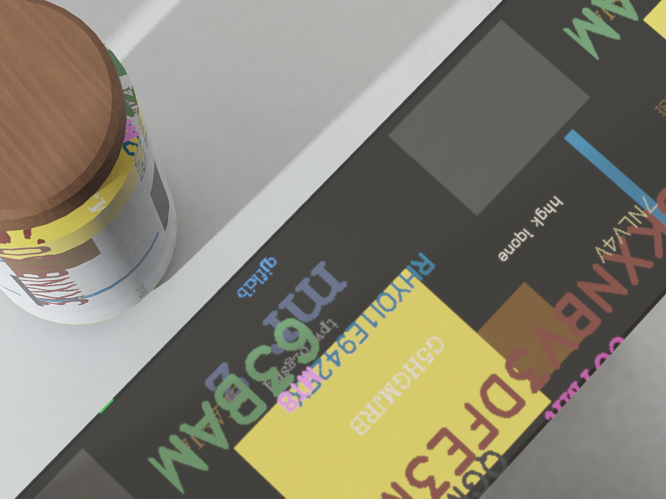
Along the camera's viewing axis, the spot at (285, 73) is 53 cm out.
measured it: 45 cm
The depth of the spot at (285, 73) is 45 cm.
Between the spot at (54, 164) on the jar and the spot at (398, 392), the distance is 11 cm.
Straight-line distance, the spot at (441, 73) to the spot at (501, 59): 1 cm.
